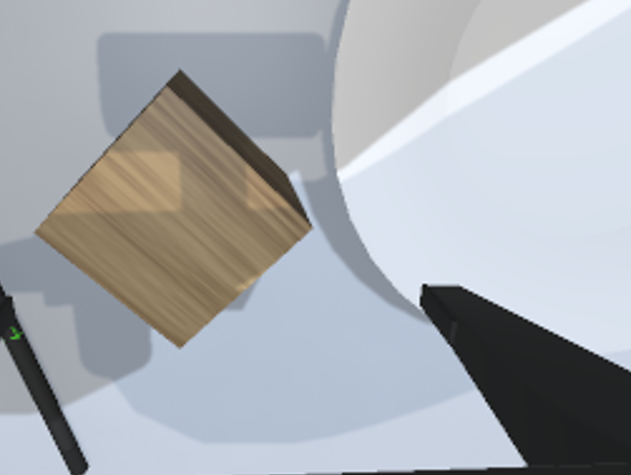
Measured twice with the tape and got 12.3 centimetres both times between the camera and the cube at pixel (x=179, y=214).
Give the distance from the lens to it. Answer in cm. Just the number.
12.3

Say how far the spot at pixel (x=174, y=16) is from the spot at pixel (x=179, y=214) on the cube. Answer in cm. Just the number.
6.5

